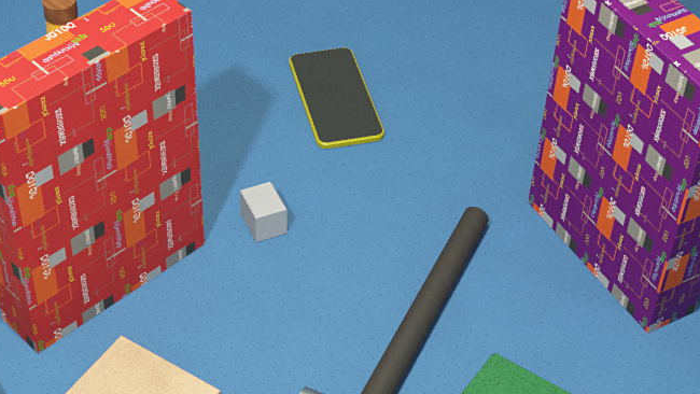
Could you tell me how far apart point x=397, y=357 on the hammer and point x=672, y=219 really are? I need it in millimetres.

260 millimeters.

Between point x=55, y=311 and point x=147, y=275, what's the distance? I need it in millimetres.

105 millimeters.

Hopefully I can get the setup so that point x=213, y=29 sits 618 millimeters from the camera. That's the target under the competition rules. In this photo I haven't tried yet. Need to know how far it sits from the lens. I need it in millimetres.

1571 millimeters.

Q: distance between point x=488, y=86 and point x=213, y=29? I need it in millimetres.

314 millimeters.

